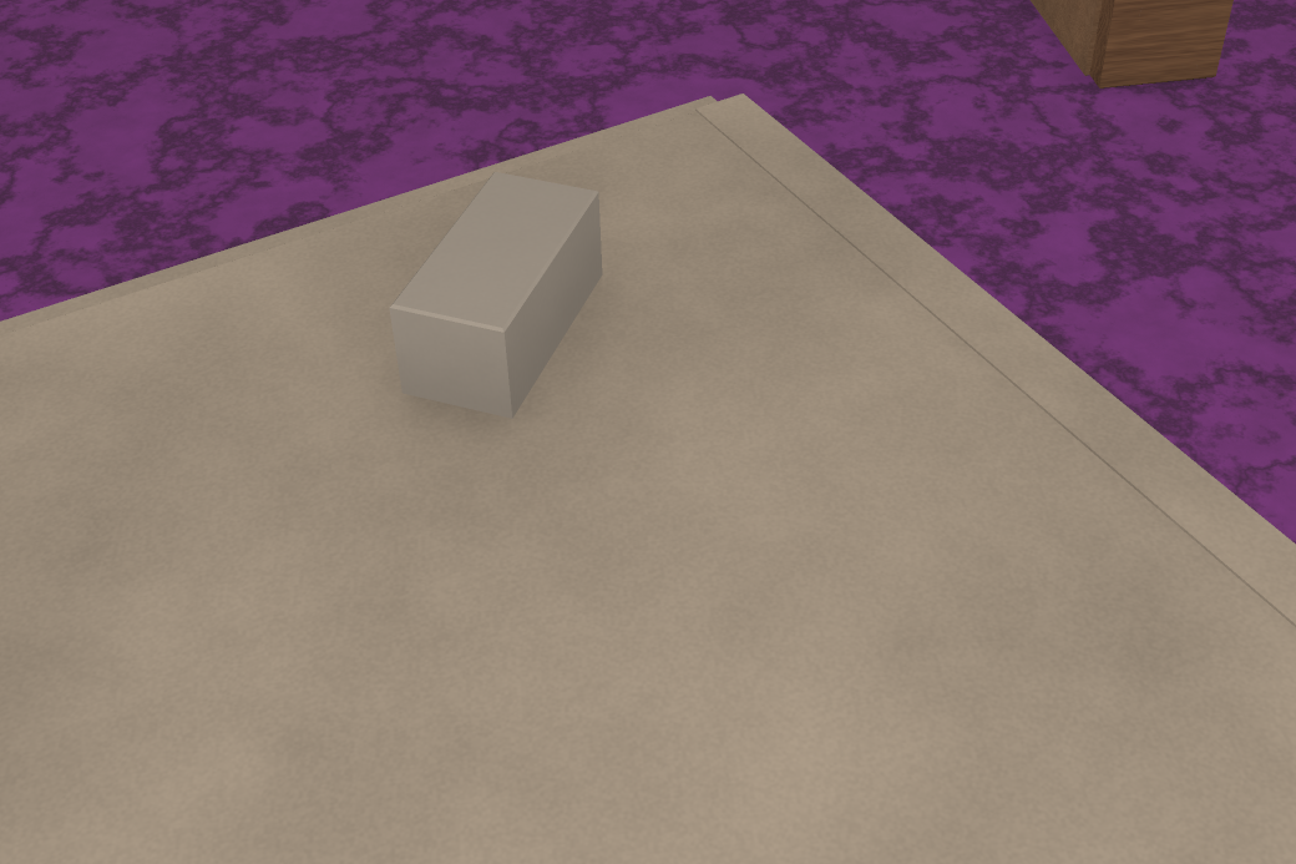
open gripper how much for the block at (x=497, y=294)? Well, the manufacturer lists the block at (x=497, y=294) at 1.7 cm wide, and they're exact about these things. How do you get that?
Real size ≈ 1.7 cm (from the question)
No estimate is needed, so the answer is 1.7 cm.
